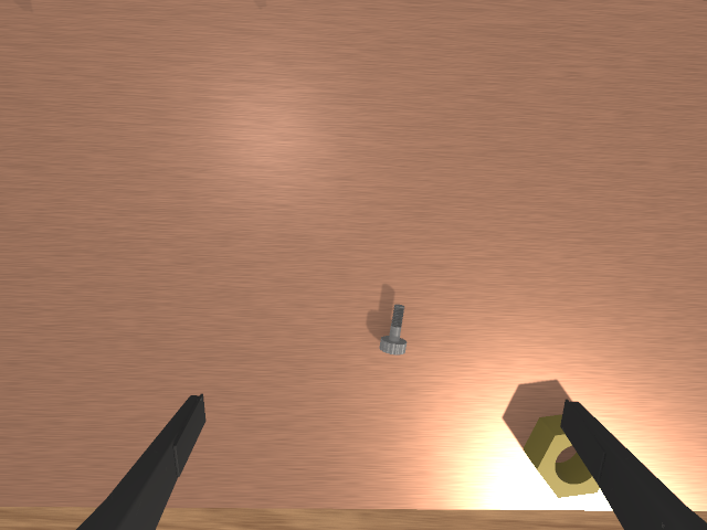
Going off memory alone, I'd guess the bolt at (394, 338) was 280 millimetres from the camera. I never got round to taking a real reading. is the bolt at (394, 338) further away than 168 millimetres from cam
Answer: Yep.
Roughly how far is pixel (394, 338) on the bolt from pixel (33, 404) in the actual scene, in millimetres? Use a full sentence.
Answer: Measured in 3D, the distance from pixel (394, 338) on the bolt to pixel (33, 404) is 206 millimetres.
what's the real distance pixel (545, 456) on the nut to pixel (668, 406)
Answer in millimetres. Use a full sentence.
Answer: A string stretched from pixel (545, 456) on the nut to pixel (668, 406) would measure 87 millimetres.
